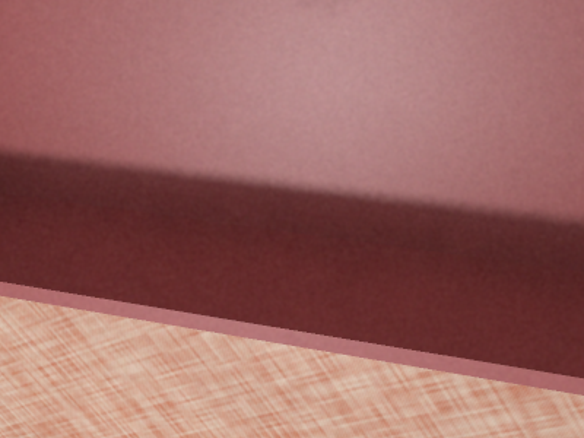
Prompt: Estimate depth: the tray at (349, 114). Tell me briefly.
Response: 19.2 cm, roughly.

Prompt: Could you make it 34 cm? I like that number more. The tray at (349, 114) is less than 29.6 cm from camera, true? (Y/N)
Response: Y

